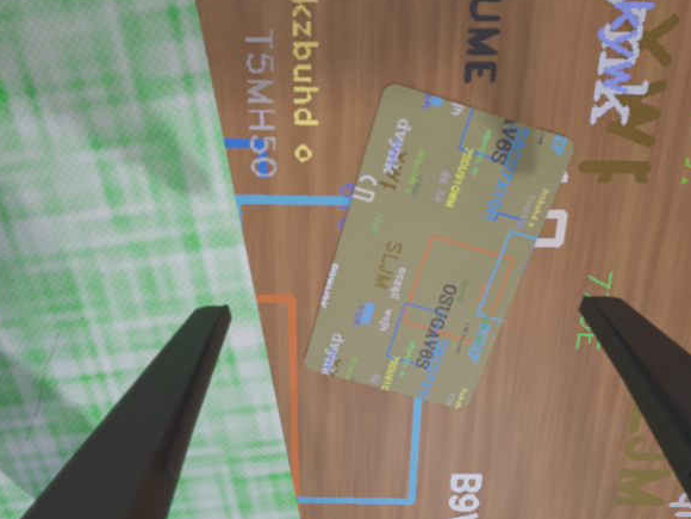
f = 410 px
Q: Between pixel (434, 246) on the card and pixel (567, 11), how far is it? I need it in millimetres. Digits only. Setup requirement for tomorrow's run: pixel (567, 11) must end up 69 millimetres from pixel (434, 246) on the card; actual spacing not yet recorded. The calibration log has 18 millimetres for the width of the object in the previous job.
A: 68
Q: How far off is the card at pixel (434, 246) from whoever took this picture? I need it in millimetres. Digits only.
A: 119
